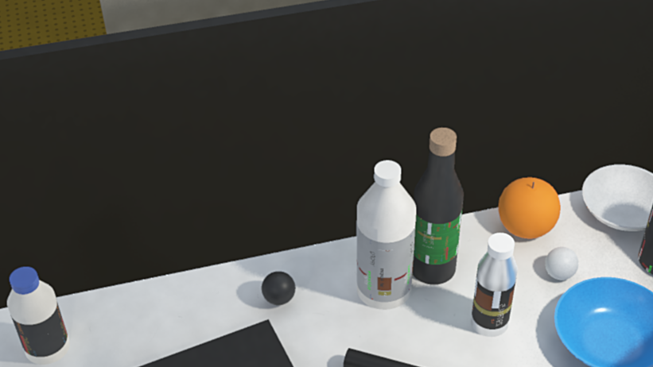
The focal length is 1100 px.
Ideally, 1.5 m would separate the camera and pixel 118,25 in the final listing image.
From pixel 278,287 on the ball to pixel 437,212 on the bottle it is 0.22 m.
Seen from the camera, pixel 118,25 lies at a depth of 2.5 m.
